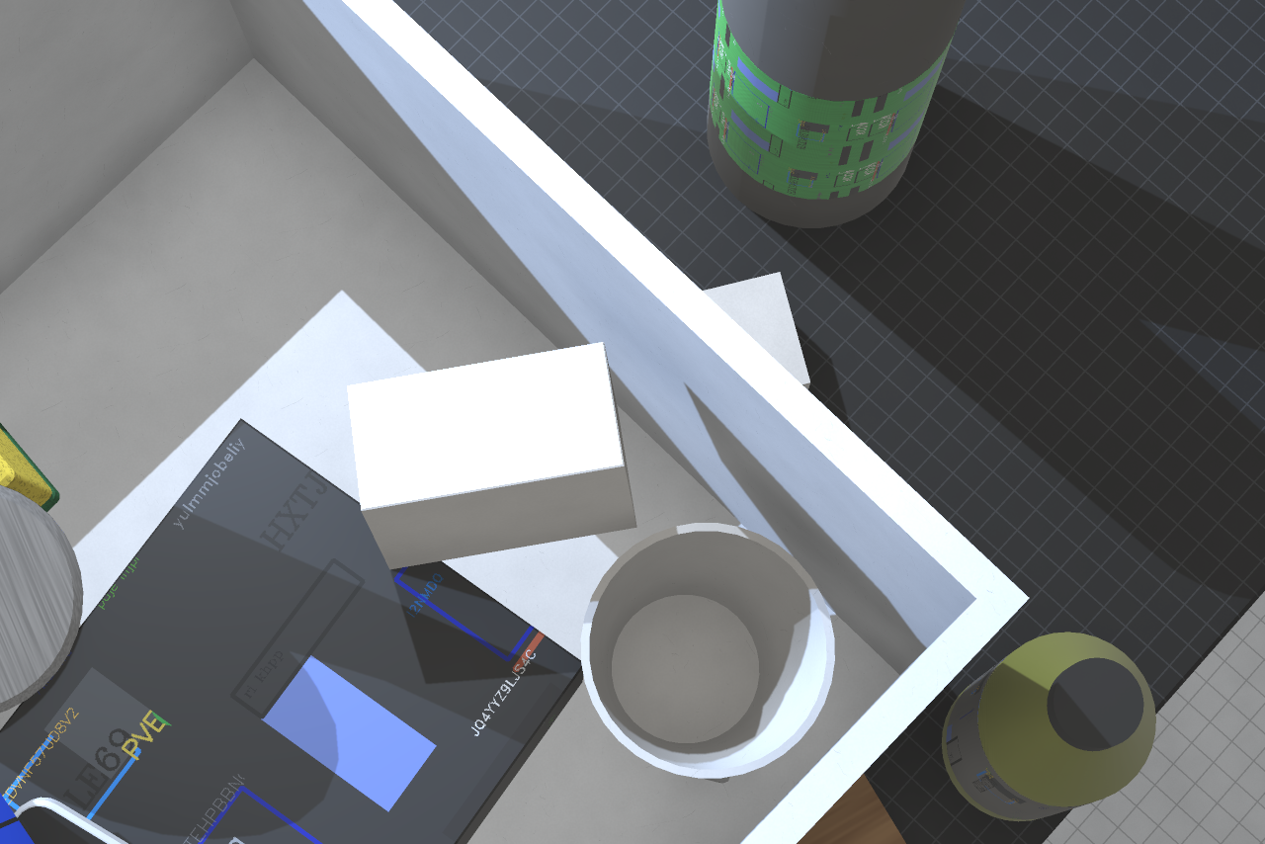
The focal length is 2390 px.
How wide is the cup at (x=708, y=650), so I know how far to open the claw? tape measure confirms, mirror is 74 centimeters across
around 9 centimeters
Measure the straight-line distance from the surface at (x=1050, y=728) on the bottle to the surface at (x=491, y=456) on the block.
around 21.1 centimeters
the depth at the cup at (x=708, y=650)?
around 92.8 centimeters
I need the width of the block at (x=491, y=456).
around 9.1 centimeters
